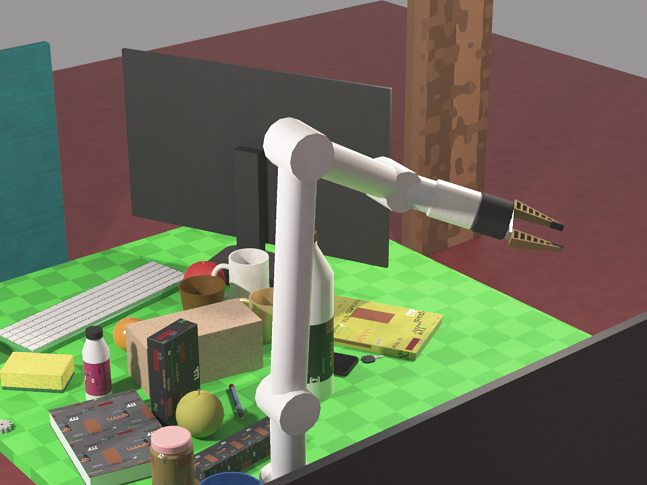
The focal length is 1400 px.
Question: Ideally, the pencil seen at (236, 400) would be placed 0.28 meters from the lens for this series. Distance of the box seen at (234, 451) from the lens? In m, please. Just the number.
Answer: 2.25

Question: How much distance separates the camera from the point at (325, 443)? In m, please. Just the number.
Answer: 2.34

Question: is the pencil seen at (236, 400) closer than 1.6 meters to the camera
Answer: no

